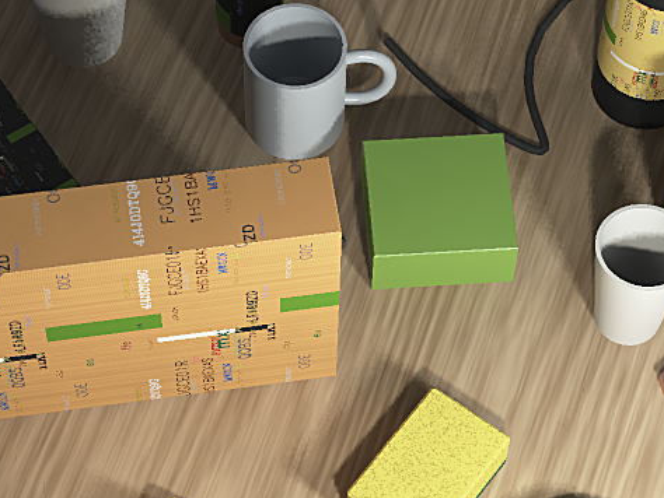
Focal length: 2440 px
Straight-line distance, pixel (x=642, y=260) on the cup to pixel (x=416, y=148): 0.6 ft.
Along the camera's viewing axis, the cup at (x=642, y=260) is 5.6 ft out.
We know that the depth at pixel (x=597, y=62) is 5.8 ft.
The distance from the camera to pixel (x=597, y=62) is 5.8 ft.
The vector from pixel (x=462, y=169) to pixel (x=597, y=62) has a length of 0.5 ft.
